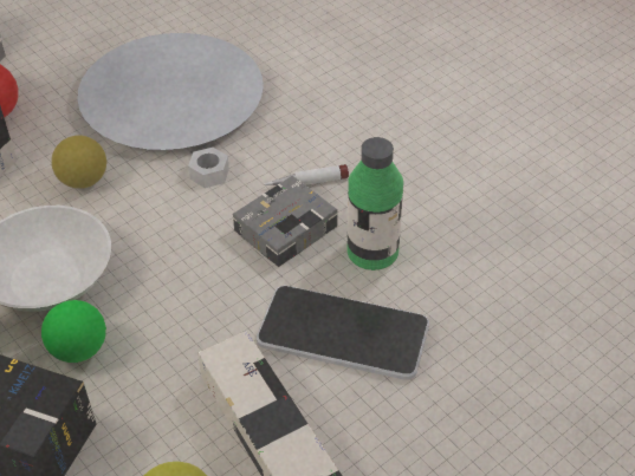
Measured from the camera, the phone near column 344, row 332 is 95.8 cm away.
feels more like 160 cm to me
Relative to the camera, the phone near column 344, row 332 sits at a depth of 95.8 cm.
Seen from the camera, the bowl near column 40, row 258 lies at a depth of 103.2 cm.
